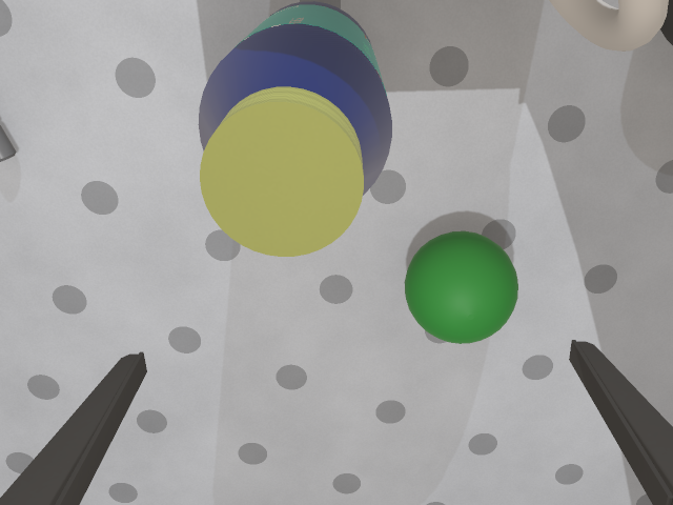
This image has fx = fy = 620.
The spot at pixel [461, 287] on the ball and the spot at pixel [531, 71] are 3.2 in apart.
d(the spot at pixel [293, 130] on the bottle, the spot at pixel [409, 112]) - 4.9 in
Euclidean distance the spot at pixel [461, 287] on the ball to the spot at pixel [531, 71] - 3.2 in
